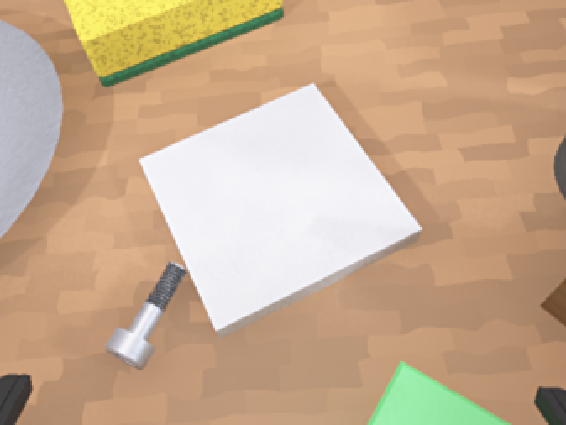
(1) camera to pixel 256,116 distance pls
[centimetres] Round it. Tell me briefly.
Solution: Close to 23 cm.
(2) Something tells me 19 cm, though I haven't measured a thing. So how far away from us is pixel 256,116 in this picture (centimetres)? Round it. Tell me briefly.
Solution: Pixel 256,116 sits about 23 cm away.
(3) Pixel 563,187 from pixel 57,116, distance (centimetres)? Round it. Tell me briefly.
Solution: About 20 cm, straight-line.
